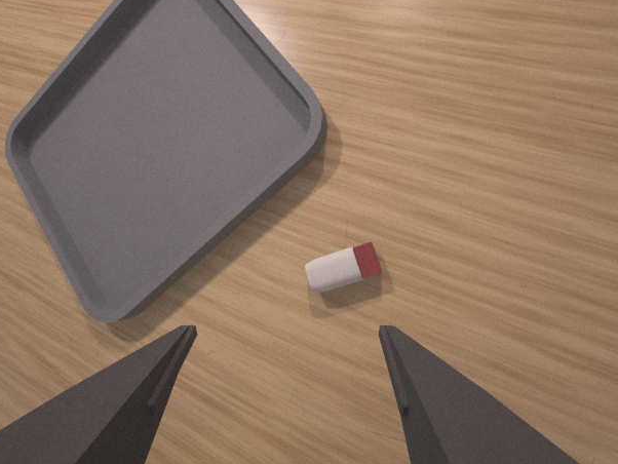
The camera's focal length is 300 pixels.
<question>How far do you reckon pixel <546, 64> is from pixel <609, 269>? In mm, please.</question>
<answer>116 millimeters</answer>
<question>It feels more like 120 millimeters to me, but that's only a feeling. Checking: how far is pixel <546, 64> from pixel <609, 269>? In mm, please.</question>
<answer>116 millimeters</answer>
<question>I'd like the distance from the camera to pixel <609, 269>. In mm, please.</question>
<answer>149 millimeters</answer>
